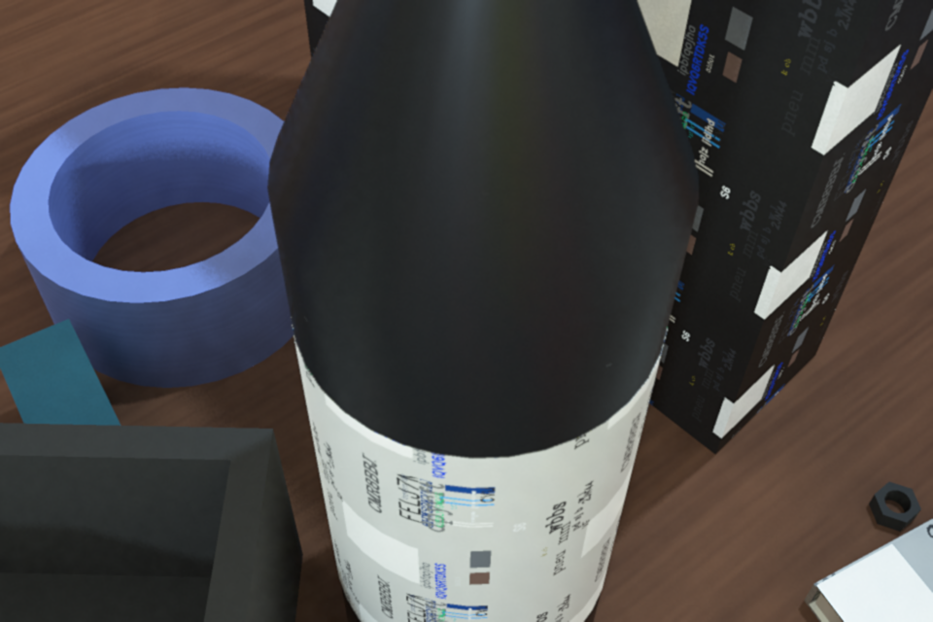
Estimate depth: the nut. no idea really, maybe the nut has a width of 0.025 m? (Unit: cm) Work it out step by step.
True size ≈ 1.6 cm
Endpoints: (876, 522), (912, 490)
Apparent size = √((912 − 876)² + (522 − 490)²) = 48 px
Focal length ≈ 1130 px
Distance = focal length × true size ÷ apparent size = 1130 × 1.6 ÷ 48 = 37.7 cm
